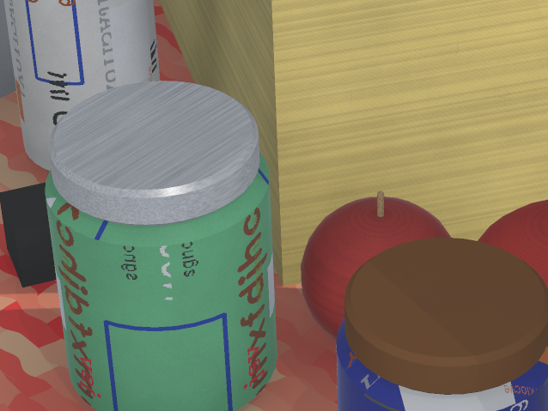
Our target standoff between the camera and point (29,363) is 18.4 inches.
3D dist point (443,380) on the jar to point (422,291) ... 1.4 inches
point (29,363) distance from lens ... 27.5 inches
